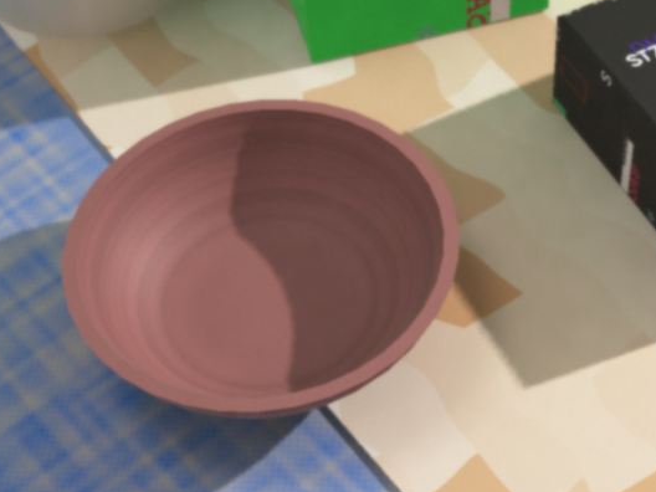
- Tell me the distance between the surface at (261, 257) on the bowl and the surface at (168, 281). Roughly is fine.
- About 2 cm
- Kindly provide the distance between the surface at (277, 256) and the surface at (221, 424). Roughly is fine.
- About 4 cm
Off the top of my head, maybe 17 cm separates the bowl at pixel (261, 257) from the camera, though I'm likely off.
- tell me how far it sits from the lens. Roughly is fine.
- About 33 cm
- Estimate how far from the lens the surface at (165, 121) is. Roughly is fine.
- About 36 cm
